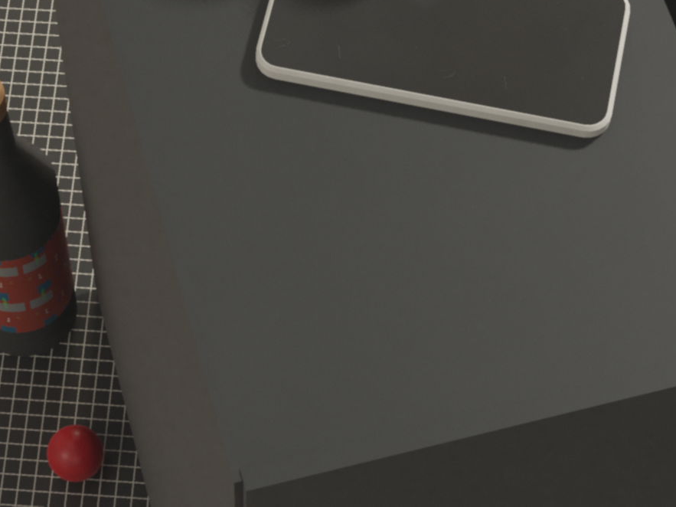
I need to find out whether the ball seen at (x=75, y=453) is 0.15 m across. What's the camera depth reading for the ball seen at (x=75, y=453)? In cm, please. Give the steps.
Real size ≈ 3.9 cm
Opposite edges: (47, 453), (103, 453)
Apparent size = 103 - 47 = 56 px
Focal length ≈ 2230 px
Distance from the camera = focal length · real size / apparent size = 2230 · 3.9 / 56 = 155.3 cm
